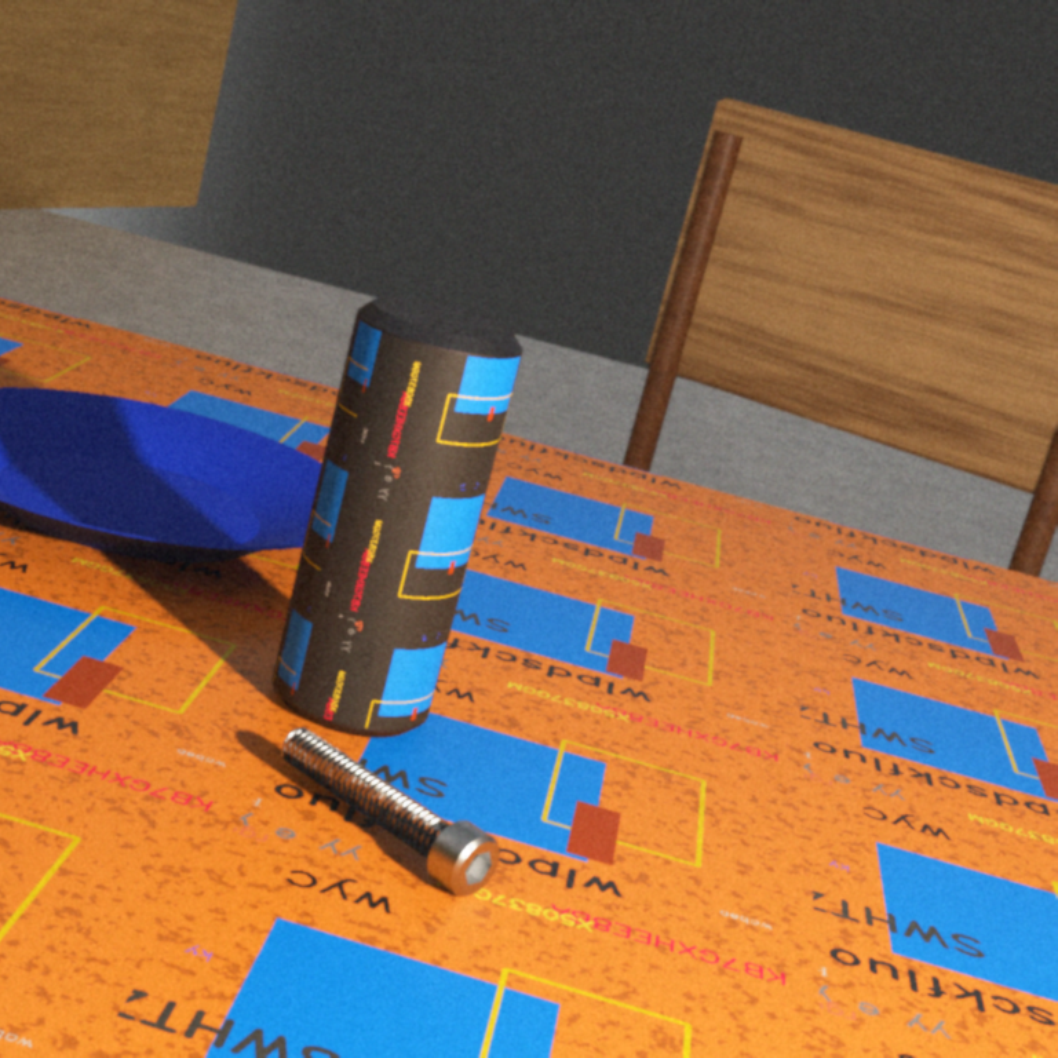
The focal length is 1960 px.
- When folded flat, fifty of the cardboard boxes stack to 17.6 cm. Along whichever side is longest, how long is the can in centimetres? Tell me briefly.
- The overall length of the can works out to 13.9 cm.
